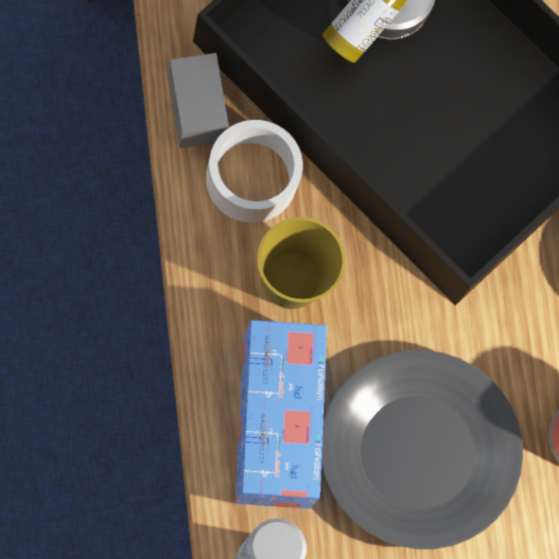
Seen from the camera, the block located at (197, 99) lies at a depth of 1.96 m.
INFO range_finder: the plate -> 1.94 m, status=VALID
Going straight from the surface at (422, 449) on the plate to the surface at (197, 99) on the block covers 0.41 m.
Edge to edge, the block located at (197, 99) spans 0.05 m.
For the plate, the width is 0.19 m.
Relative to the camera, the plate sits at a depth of 1.94 m.
